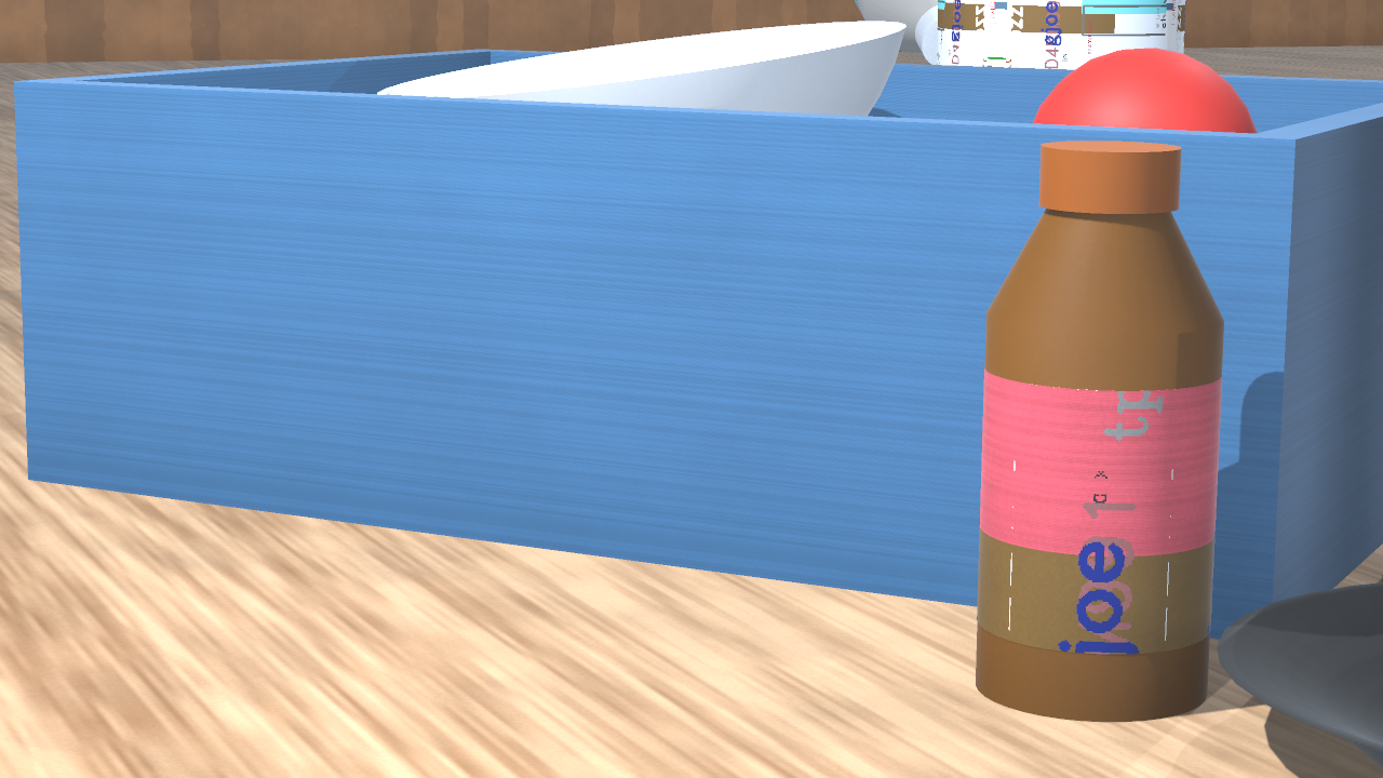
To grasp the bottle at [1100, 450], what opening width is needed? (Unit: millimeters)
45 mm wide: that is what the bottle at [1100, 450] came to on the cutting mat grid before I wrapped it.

45

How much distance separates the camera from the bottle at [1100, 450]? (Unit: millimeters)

487

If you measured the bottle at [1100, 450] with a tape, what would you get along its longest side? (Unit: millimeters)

111

